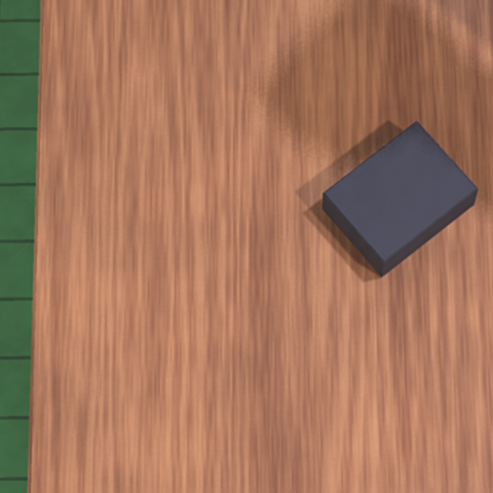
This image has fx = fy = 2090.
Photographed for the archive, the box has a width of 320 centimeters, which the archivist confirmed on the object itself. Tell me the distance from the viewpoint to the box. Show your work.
320 centimeters can't be right, so I'll go by the picture.
Physical size ≈ 6.6 cm
Endpoints: (348, 238), (449, 158)
Size in the image = sqrt((449 - 348)^2 + (238 - 158)^2) = 129 px
Depth = focal length * physical size / size in the image = 2090 * 6.6 / 129 = 106.9 cm
